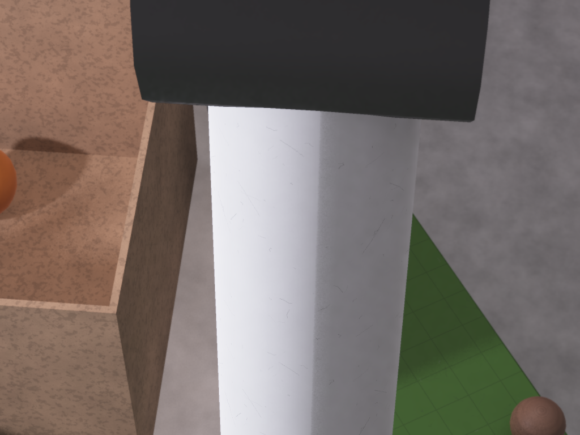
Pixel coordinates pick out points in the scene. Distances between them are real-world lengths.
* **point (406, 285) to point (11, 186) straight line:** 320 millimetres
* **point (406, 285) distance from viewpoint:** 1189 millimetres
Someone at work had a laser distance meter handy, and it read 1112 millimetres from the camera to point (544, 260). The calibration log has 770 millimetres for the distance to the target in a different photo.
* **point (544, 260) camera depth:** 1112 millimetres
